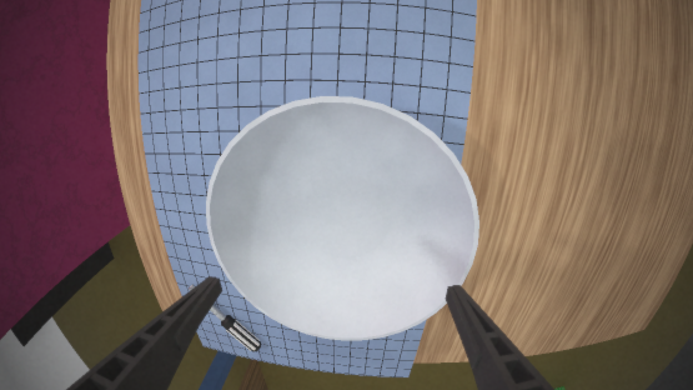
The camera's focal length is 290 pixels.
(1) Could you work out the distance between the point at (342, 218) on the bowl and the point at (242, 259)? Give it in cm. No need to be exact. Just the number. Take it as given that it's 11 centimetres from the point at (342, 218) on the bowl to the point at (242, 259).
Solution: 11
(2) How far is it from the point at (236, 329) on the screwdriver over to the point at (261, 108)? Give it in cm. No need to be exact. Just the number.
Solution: 30
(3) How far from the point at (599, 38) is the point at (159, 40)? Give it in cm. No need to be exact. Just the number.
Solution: 46
